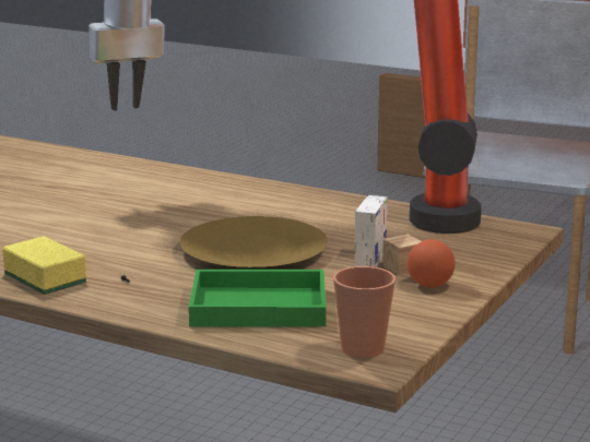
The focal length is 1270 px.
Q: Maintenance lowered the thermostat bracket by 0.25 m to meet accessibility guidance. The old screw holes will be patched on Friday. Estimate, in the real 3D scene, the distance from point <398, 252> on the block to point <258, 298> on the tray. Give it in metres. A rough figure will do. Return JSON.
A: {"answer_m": 0.2}
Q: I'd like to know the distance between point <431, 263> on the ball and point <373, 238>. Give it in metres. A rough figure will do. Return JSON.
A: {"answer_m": 0.1}
